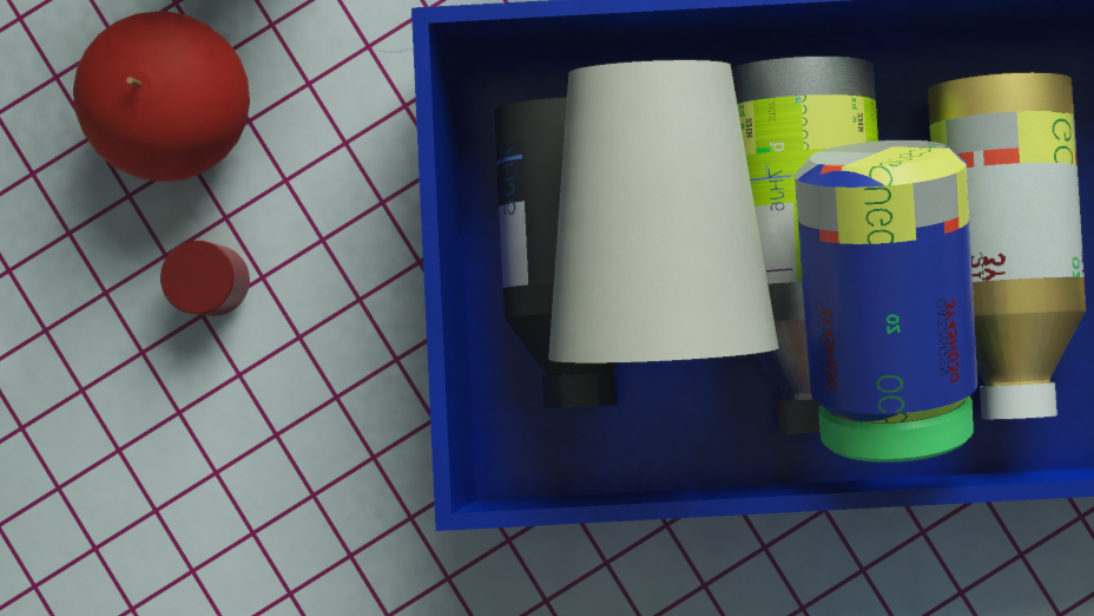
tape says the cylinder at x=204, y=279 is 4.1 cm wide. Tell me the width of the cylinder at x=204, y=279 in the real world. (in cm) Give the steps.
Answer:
Real span = 4.1 cm (as stated)
There's nothing to calculate: the width is 4.1 cm.
